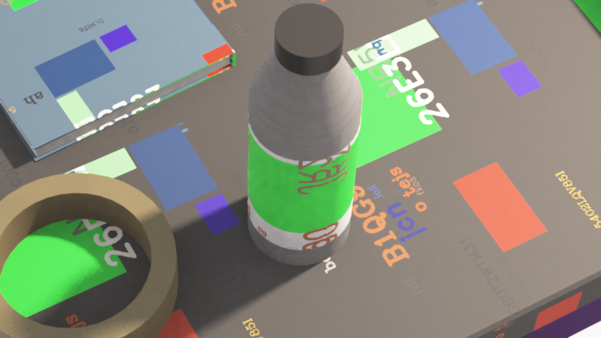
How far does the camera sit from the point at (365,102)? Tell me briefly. Close to 90 cm.
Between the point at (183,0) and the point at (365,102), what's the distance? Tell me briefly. 11.6 cm or so.
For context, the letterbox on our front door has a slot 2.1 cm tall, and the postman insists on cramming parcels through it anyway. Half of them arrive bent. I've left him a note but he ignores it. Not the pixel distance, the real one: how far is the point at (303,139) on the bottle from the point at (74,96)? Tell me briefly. Roughly 17.8 cm in a straight line.
